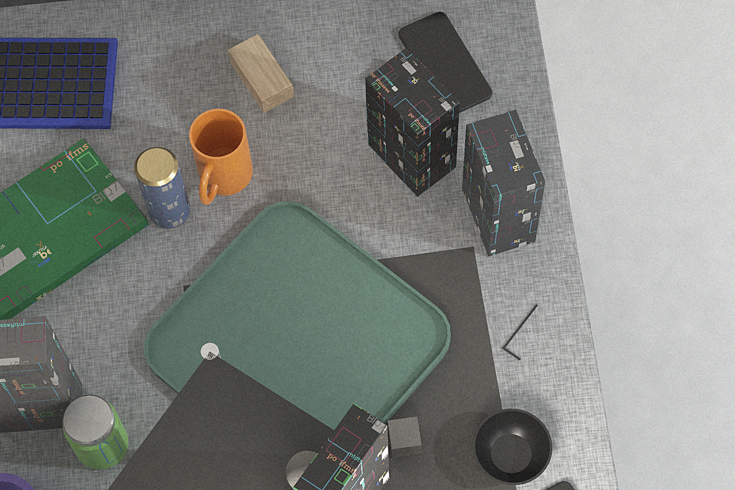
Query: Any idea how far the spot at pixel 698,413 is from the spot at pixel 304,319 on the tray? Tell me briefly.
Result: ~3.1 feet
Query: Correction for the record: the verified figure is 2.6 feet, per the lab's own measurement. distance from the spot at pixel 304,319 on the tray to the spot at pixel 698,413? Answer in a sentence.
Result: It comes to 2.6 feet.
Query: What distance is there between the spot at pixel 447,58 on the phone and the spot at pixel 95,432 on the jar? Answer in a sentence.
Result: It comes to 1.9 feet.
